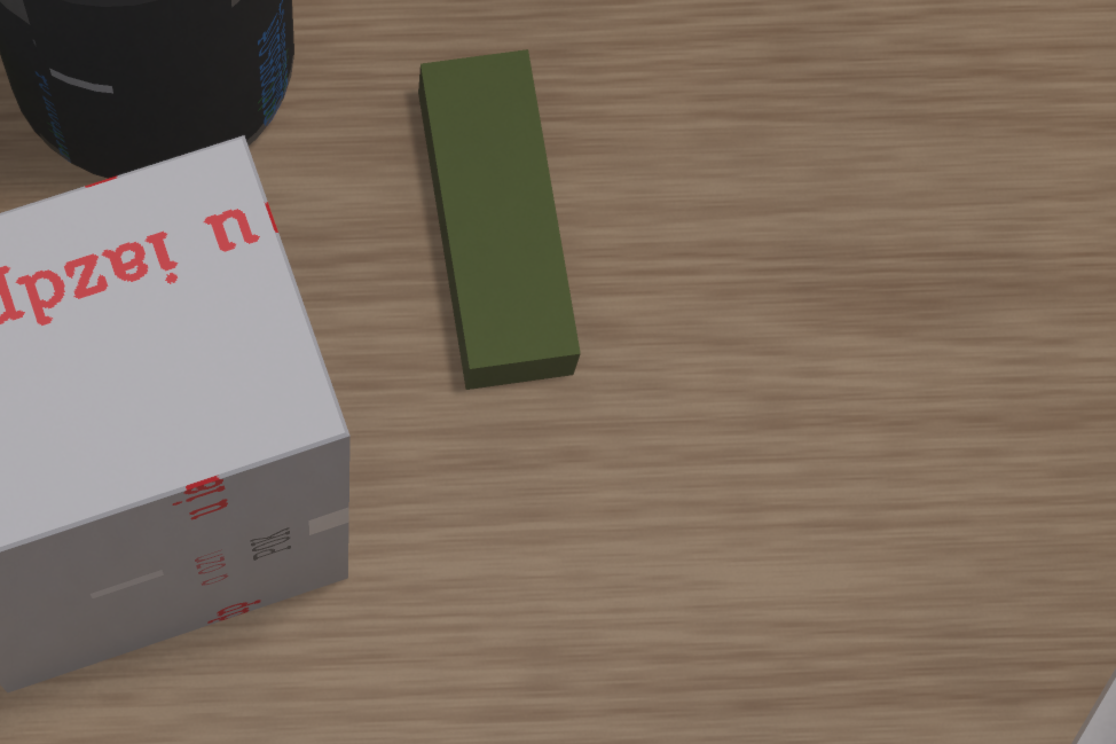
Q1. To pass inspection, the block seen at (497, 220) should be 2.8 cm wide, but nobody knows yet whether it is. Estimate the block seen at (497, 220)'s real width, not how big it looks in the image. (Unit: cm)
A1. about 3.1 cm

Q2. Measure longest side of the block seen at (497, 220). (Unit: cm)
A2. about 8.8 cm

